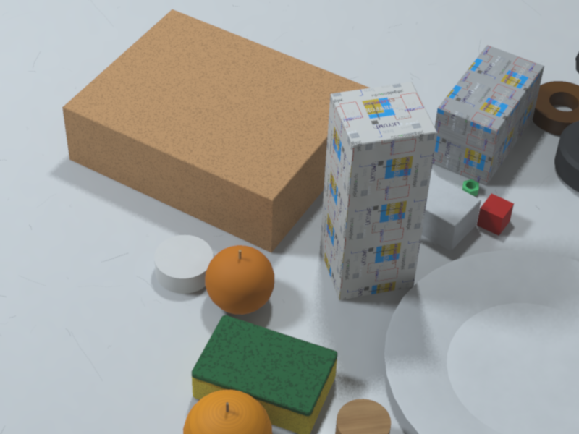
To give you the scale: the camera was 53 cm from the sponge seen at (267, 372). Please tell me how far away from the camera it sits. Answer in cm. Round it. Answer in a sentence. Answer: The camera sees the sponge seen at (267, 372) at a depth of 53 cm.
